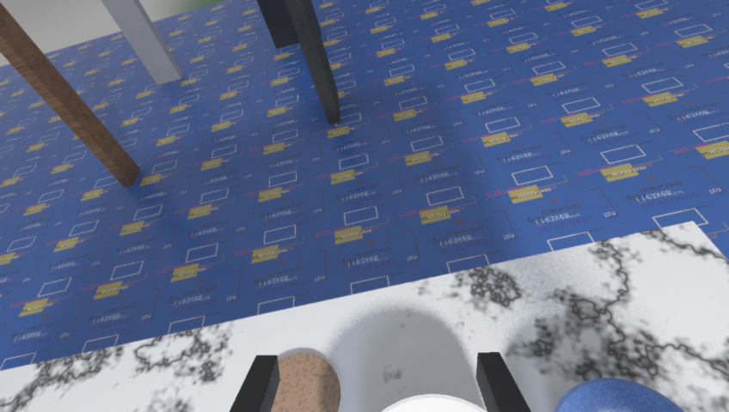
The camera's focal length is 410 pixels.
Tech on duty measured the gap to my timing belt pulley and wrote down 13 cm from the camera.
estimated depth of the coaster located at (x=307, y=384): 43 cm
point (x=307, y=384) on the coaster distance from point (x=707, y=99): 213 cm
